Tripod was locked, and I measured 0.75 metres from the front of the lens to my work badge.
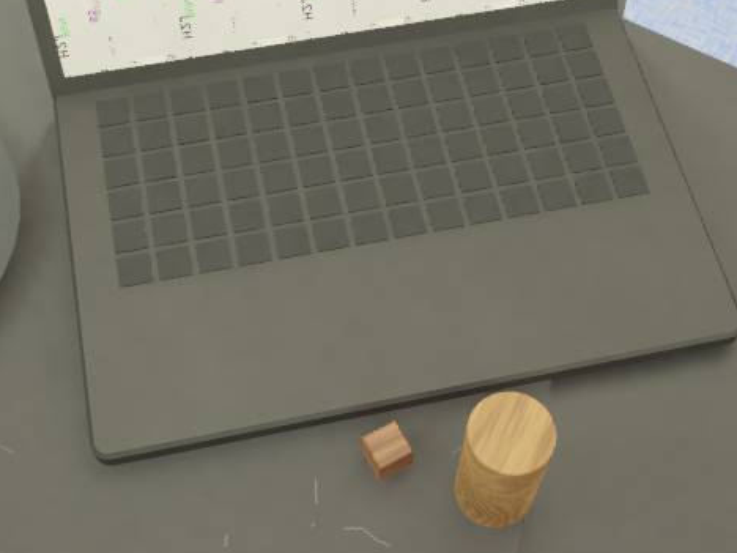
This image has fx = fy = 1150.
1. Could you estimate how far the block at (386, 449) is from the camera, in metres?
about 0.498 metres
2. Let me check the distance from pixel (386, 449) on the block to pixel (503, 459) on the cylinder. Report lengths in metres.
about 0.072 metres
